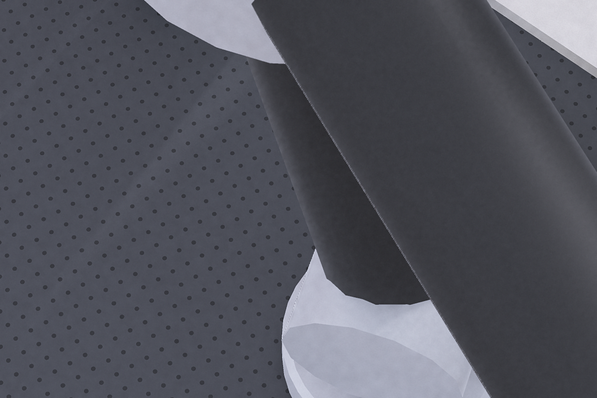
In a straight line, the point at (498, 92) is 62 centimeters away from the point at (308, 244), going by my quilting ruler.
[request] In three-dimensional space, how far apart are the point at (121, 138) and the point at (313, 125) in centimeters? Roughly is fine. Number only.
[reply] 49
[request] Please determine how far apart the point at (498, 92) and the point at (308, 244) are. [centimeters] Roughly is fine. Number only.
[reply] 62
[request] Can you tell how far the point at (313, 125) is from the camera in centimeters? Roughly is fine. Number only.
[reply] 103
